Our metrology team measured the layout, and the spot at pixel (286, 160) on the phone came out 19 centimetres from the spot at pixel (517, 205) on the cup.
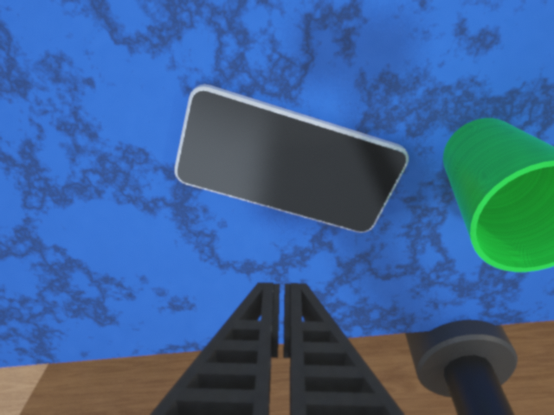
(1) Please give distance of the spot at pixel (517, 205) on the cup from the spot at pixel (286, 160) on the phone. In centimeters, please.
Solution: 19 centimeters
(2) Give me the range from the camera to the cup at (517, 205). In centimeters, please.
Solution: 34 centimeters
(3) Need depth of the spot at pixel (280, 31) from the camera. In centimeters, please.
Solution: 31.8 centimeters
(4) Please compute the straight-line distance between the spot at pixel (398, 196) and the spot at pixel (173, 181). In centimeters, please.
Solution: 20.8 centimeters
